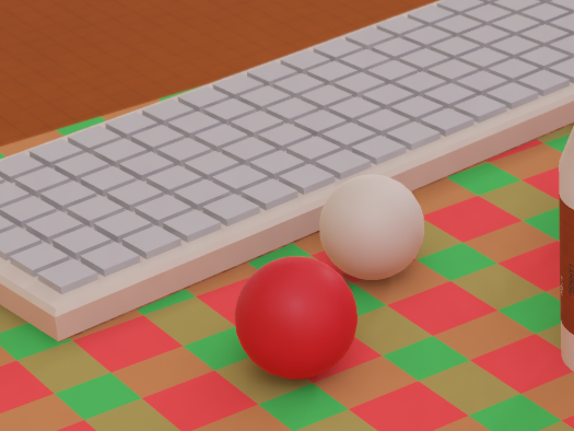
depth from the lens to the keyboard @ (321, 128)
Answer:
91 centimeters
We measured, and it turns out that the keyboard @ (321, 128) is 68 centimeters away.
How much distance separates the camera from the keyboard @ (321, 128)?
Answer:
68 centimeters
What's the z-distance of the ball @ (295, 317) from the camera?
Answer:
55 centimeters
